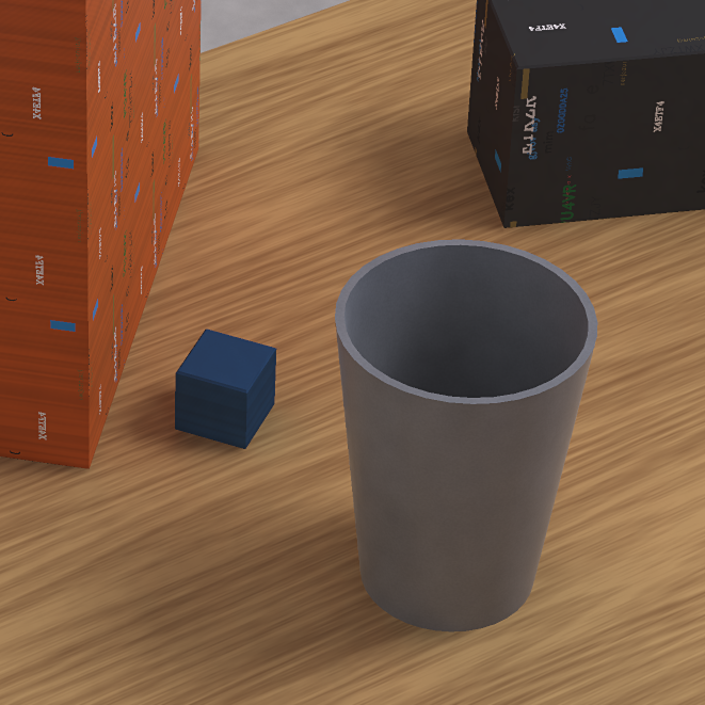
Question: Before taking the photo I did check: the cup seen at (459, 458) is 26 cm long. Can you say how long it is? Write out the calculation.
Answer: Real span: about 26.0 cm (your figure)
So the length is 26.0 cm.
